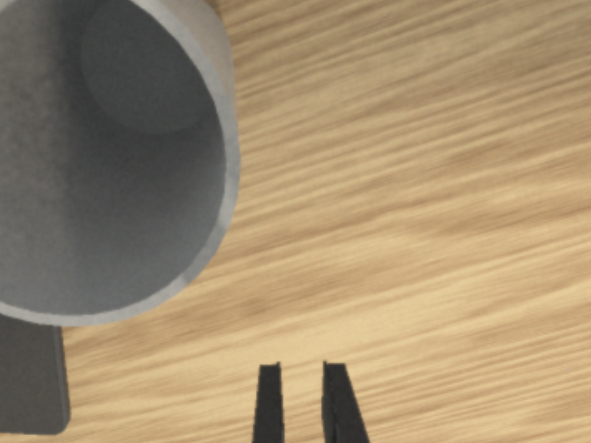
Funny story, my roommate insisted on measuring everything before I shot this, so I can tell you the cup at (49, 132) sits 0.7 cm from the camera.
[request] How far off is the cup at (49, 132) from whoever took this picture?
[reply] Roughly 20.9 cm. The 0.7 cm figure must have the wrong number or unit.
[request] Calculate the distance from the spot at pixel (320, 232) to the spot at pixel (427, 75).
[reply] 7.4 cm
